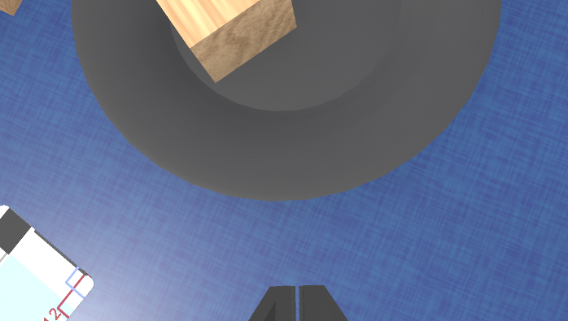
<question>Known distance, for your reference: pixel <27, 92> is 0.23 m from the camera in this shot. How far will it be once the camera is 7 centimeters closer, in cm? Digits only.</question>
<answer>16</answer>
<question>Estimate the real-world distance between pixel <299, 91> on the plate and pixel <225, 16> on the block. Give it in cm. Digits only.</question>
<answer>4.5</answer>
